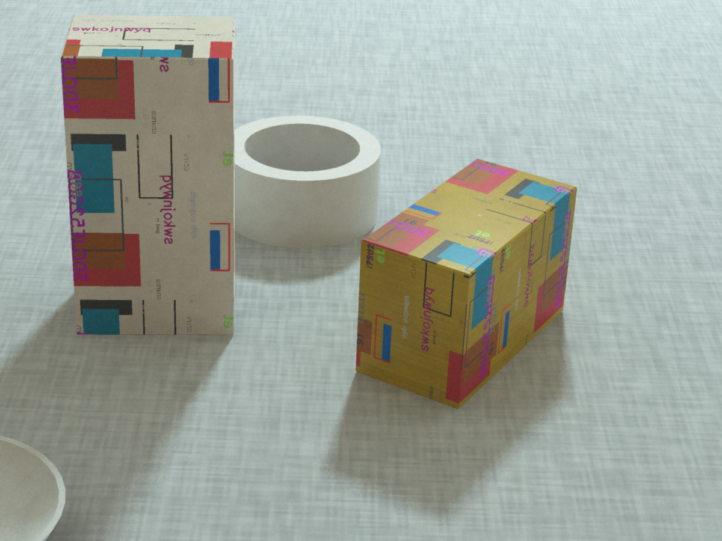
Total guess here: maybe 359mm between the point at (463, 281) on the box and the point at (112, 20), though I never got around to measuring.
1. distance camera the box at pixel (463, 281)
~812mm
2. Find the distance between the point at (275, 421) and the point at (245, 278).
~157mm
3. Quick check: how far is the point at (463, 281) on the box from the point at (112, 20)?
~246mm
